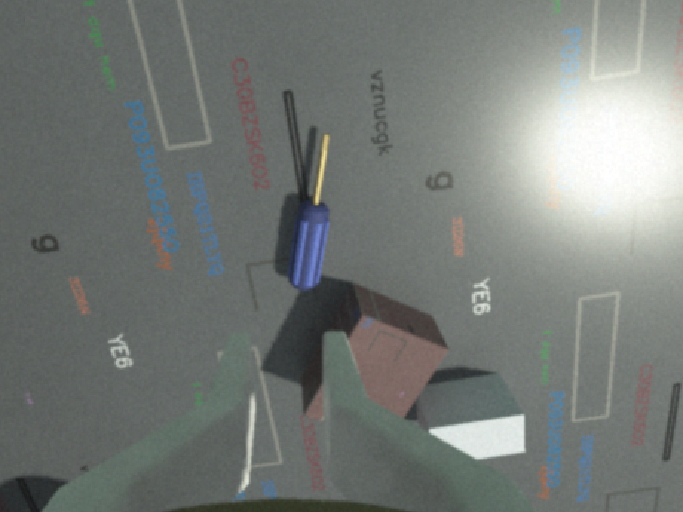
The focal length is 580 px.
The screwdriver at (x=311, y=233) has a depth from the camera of 371mm.
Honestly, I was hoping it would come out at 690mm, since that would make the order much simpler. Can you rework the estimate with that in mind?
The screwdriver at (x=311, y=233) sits 371mm from the camera.
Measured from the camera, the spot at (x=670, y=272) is 432mm away.
